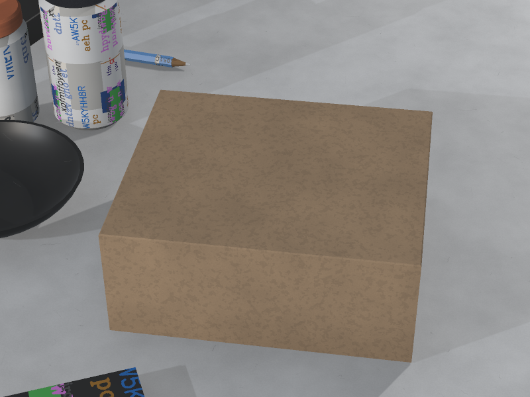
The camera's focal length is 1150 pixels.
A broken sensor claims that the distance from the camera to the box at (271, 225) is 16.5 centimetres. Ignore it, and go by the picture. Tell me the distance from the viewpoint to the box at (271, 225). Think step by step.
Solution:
True size ≈ 19.7 cm
Edge pixels: (108, 211), (423, 237)
Apparent size = √((423 − 108)² + (237 − 211)²) = 316 px
Distance = focal length × true size / apparent size = 1150 × 19.7 / 316 = 71.7 cm
